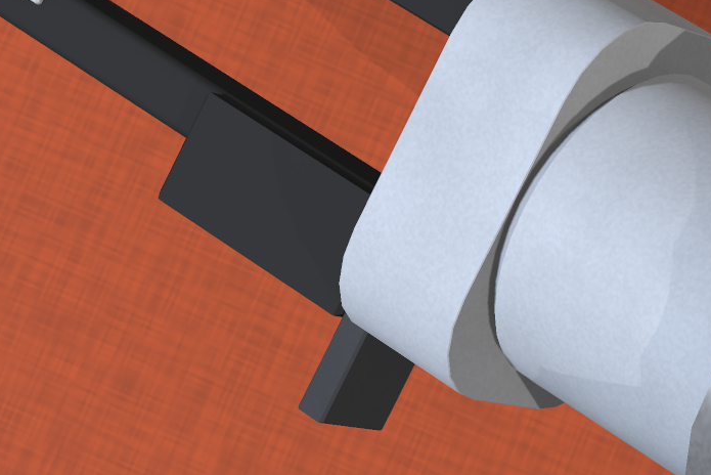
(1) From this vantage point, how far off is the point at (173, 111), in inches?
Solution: 28.2
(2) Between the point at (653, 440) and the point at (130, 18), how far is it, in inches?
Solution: 5.8
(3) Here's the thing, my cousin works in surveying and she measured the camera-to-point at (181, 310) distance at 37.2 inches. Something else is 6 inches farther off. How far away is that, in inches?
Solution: 43.2
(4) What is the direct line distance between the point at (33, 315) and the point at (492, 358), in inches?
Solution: 9.7
